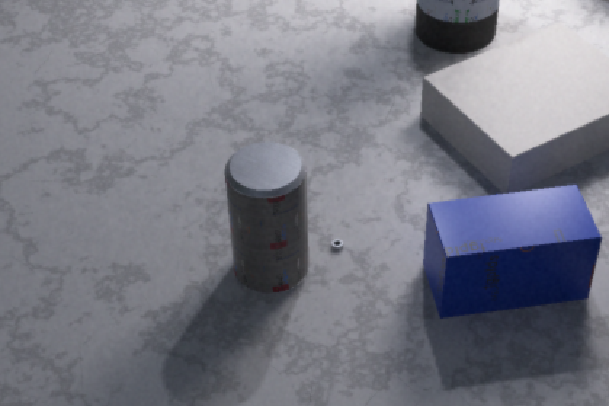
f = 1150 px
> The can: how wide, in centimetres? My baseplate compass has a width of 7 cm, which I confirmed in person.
6.3 cm.
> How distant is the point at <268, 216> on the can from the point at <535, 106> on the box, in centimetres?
31.4 cm.
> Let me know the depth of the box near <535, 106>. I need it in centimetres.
108.3 cm.
